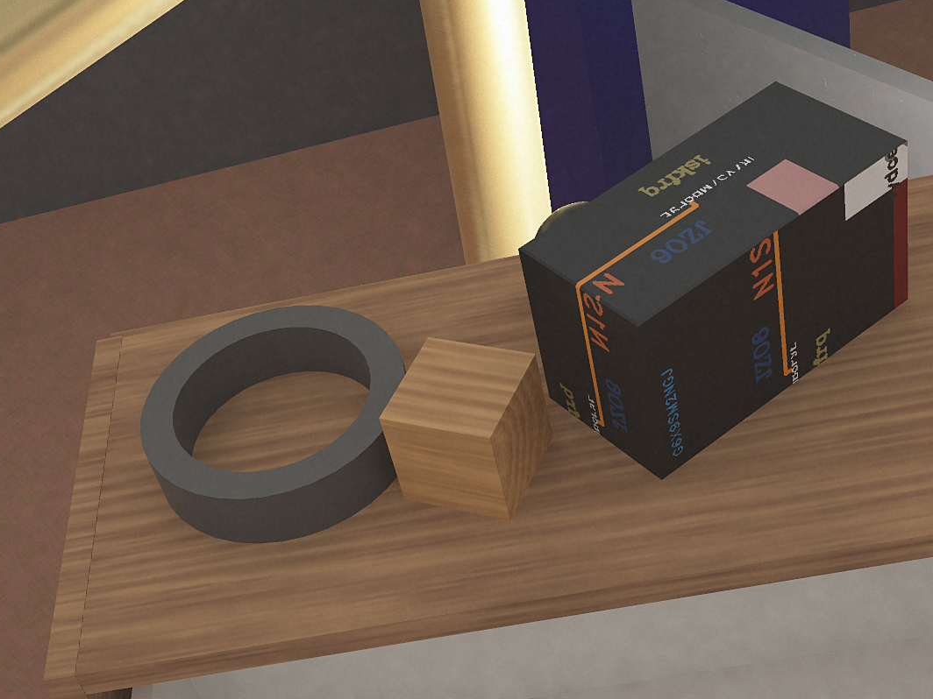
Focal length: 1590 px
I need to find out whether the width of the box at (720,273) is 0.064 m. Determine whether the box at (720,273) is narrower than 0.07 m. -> No
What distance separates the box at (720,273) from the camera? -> In camera coordinates, the box at (720,273) has a depth of 0.512 m.
